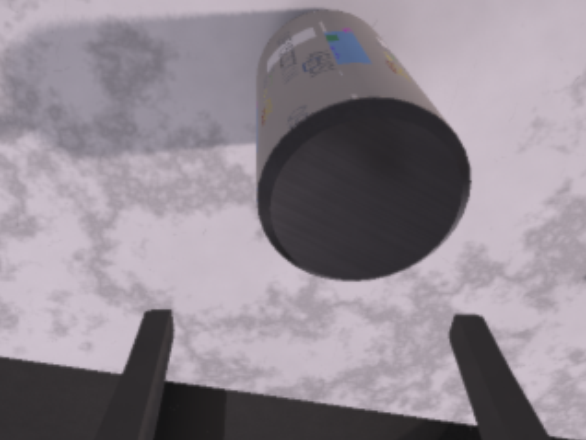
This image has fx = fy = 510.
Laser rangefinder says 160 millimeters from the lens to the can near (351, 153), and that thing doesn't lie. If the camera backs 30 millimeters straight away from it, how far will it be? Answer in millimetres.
Going by the figure you gave, it's 190 millimeters.
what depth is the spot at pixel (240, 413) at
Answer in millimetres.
1838 millimeters from the camera.
